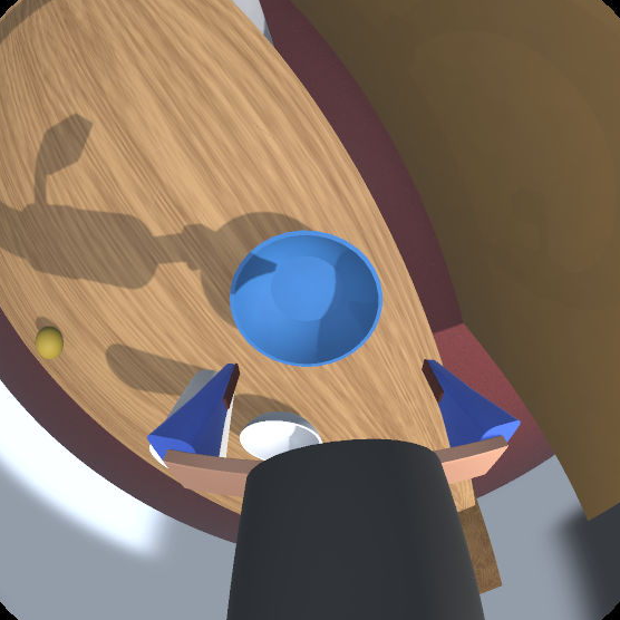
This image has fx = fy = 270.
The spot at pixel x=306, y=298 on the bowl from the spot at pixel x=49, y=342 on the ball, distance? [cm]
31.6cm or so.
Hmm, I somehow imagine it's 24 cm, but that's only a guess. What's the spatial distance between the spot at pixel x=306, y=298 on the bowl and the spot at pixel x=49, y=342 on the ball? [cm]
My estimate is 31.6cm.
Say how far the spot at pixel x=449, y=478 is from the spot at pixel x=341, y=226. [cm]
The distance is about 16.9cm.
